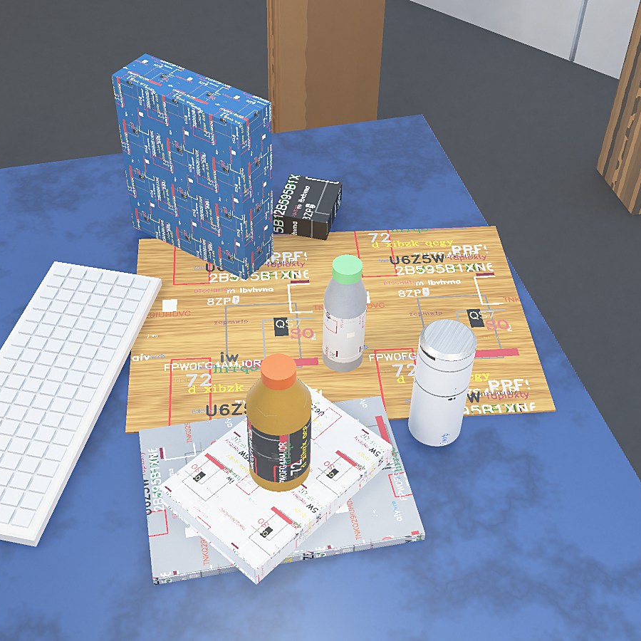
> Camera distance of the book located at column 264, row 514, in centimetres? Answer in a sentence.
The range from the camera to the book located at column 264, row 514 is 88.7 centimeters.
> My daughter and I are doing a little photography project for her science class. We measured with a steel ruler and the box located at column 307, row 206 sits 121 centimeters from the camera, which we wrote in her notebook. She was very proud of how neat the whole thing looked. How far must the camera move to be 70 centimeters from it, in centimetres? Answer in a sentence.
Going by the figure you gave, it's 51 centimeters.
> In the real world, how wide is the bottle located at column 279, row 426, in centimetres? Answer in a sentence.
For the bottle located at column 279, row 426, the width is 5.5 centimeters.
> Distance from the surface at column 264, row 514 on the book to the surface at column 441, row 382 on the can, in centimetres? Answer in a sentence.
From the surface at column 441, row 382 on the can to the surface at column 264, row 514 on the book it is 20.2 centimeters.
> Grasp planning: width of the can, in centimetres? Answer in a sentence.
For the can, the width is 5.1 centimeters.
